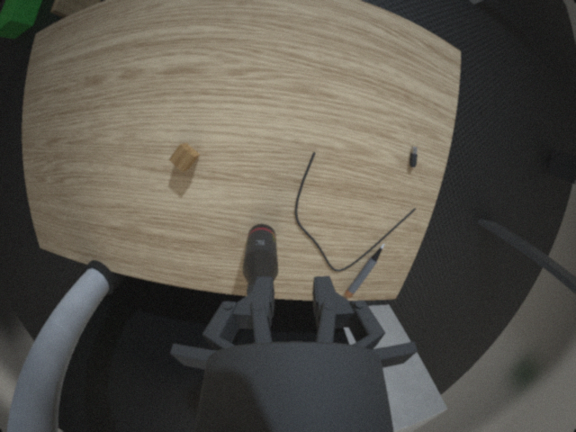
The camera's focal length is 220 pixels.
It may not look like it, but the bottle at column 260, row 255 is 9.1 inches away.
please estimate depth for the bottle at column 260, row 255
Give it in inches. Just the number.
9.1
